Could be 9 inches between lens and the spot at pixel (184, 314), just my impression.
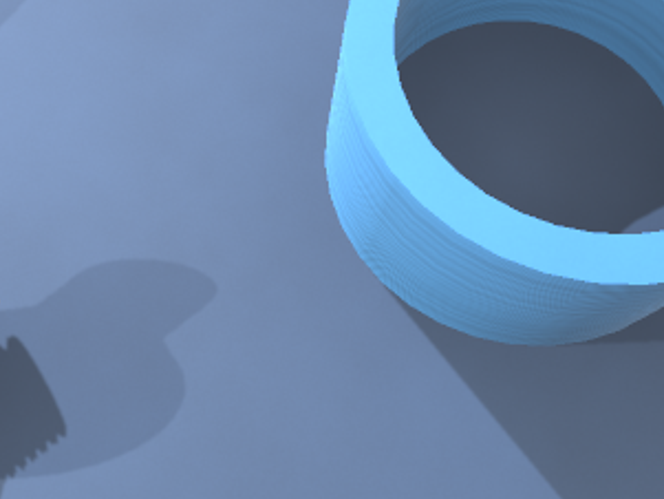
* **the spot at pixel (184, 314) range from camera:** 7.4 inches
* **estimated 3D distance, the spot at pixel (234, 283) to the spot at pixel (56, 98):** 2.7 inches
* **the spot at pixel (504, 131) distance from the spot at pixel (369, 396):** 2.9 inches
